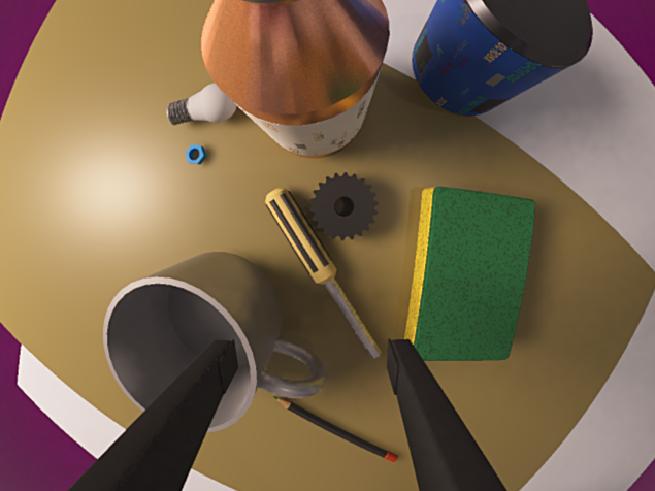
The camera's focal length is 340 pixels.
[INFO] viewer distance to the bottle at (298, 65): 85 mm
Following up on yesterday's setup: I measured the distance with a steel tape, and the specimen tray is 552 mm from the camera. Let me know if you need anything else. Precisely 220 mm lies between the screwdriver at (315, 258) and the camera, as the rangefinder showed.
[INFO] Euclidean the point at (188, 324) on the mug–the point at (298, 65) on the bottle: 218 mm
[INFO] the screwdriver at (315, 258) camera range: 220 mm
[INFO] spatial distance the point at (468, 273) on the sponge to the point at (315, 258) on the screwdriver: 101 mm
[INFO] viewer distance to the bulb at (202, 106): 200 mm
